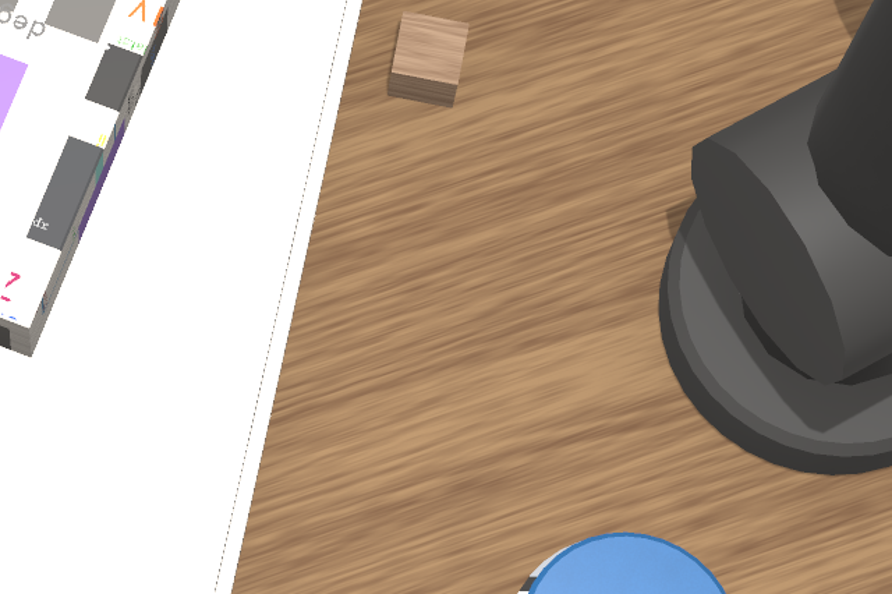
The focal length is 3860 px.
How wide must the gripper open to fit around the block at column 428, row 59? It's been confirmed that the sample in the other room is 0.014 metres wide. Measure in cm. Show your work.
Distance ≈ 151.0 cm
Endpoints: (395, 53), (460, 65)
Size in pixels = √((460 − 395)² + (65 − 53)²) = 66 px
True size = distance × size in pixels / focal length = 151.0 × 66 / 3860 = 2.6 cm
